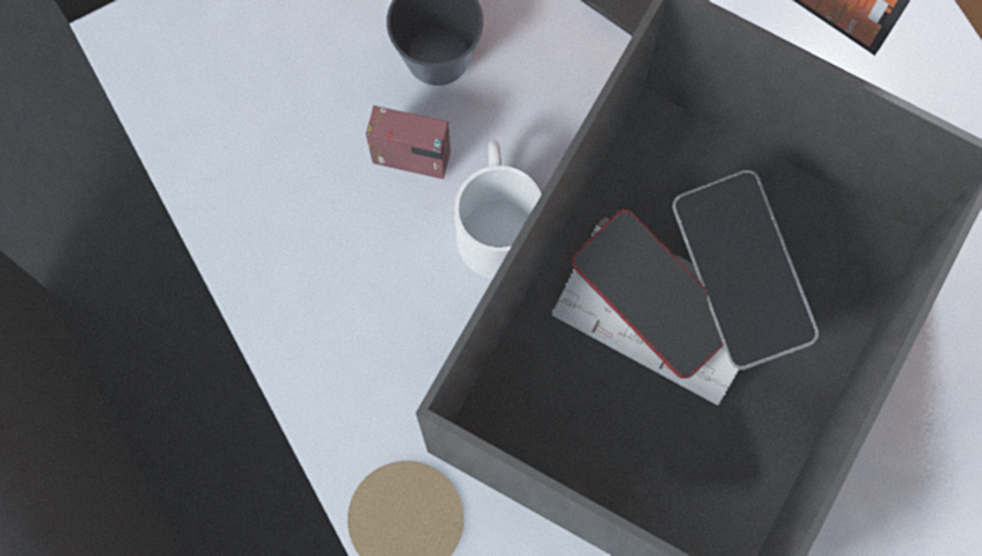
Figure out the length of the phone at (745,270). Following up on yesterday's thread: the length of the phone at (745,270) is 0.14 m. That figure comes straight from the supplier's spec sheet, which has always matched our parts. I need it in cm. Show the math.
Real span: about 14.0 cm (as stated)
There's nothing to calculate: the length is 14.0 cm.
